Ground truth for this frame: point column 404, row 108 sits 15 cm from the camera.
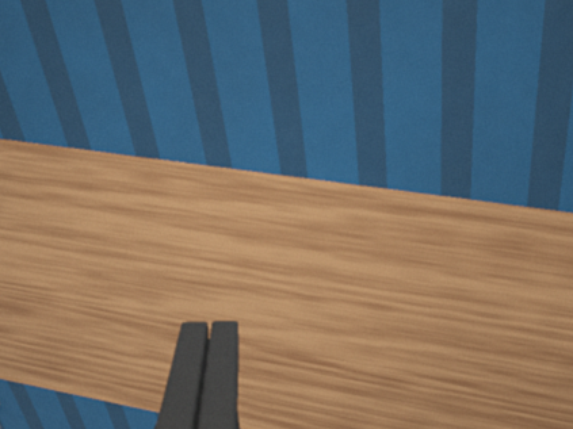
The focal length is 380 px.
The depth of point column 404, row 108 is 15 cm.
